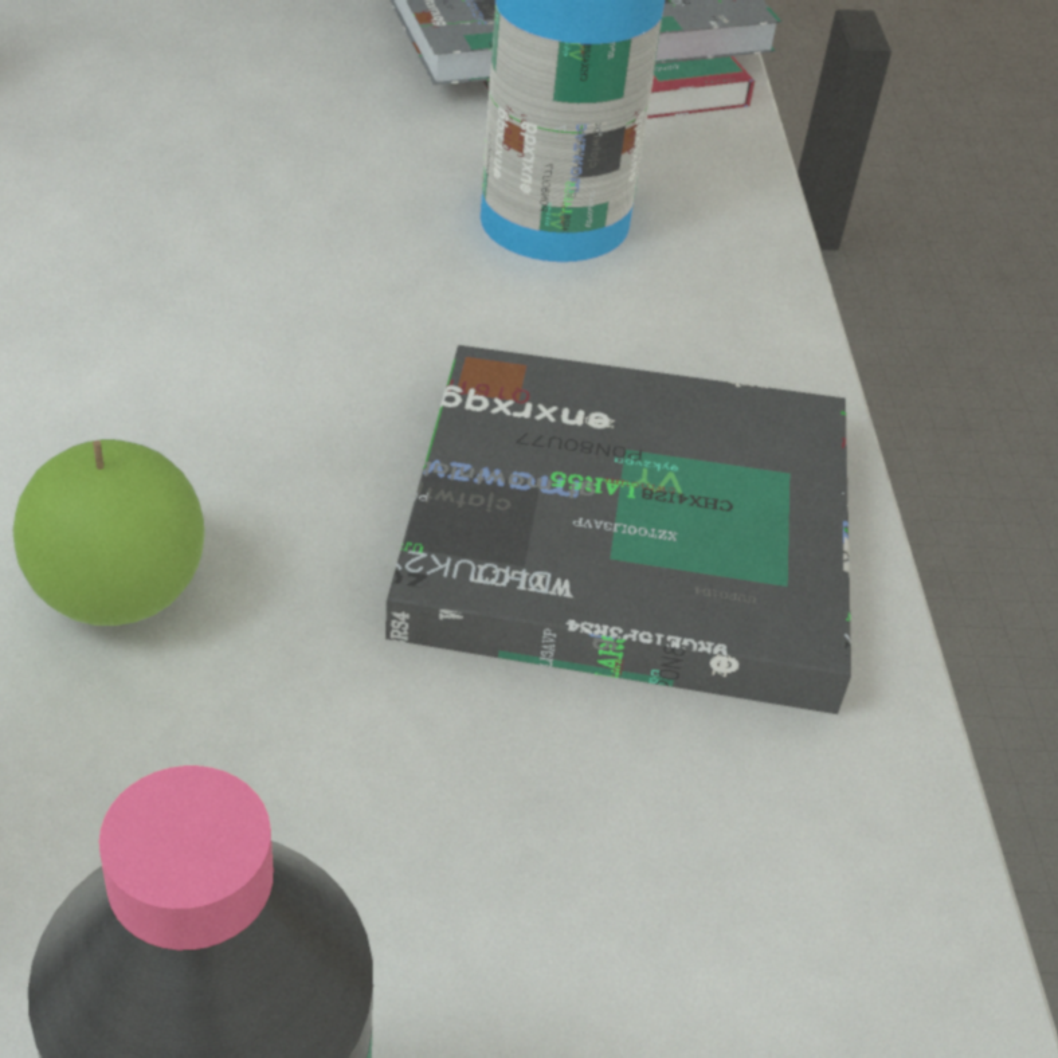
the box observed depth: 0.521 m.
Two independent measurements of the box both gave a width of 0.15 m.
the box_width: 0.15 m.
